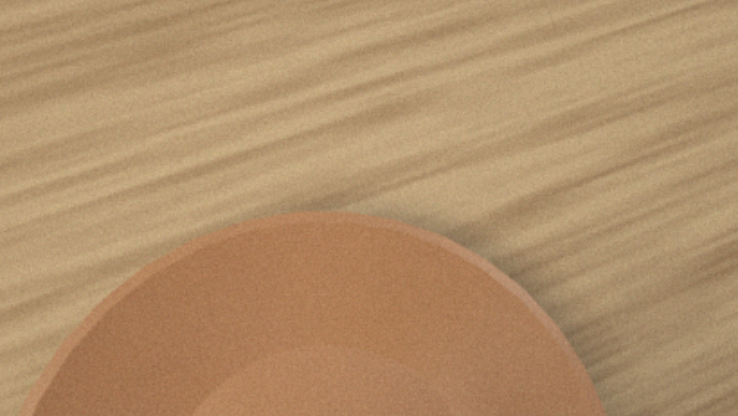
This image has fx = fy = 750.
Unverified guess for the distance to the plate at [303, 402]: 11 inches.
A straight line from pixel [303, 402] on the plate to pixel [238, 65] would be 4.2 inches long.
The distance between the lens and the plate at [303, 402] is 8.3 inches.
